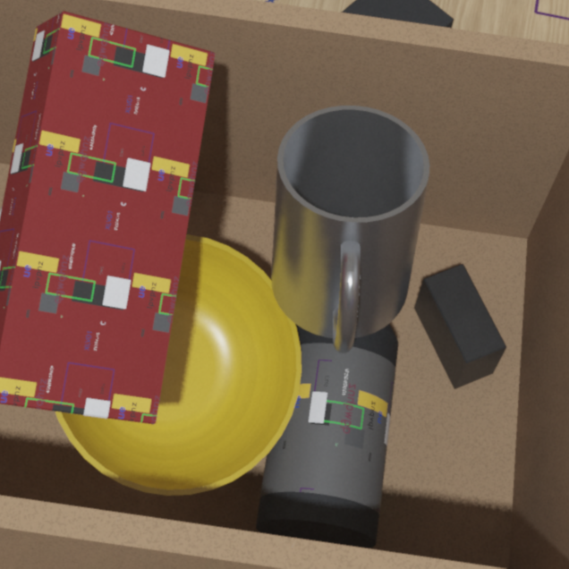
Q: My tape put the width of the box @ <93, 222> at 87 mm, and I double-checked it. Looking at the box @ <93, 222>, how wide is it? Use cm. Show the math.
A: Actual size: about 8.7 cm (your figure)
So the width is 8.7 cm.
